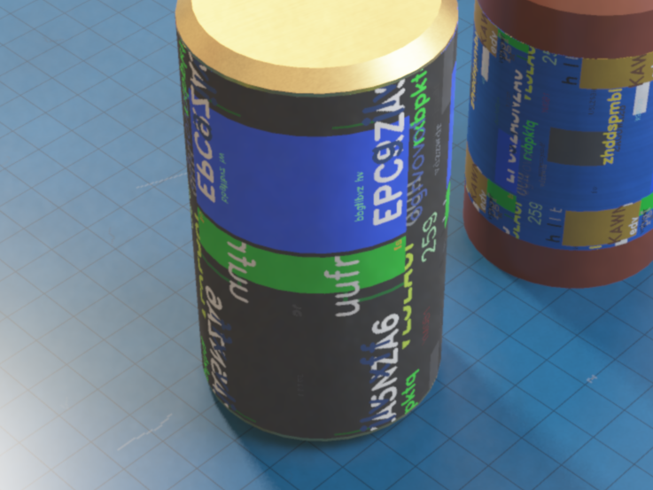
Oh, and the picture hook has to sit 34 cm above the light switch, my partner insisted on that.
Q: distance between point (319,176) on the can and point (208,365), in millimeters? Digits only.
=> 89
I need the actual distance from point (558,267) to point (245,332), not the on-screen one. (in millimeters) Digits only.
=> 108
